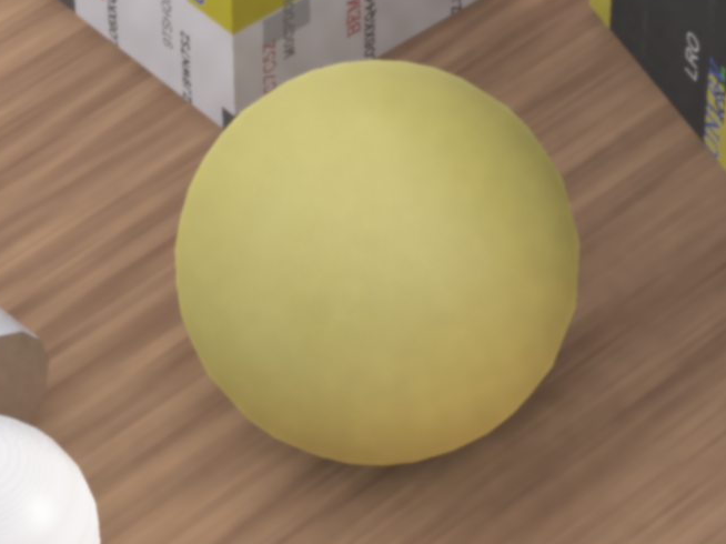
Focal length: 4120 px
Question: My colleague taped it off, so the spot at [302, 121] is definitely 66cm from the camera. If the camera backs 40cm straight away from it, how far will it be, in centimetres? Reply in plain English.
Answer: That would be 106cm.

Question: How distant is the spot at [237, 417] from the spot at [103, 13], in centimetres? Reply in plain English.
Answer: Between the spot at [103, 13] and the spot at [237, 417], the distance is 10.3cm.

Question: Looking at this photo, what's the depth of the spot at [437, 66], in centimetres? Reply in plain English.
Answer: The camera depth at the spot at [437, 66] is 76.9cm.

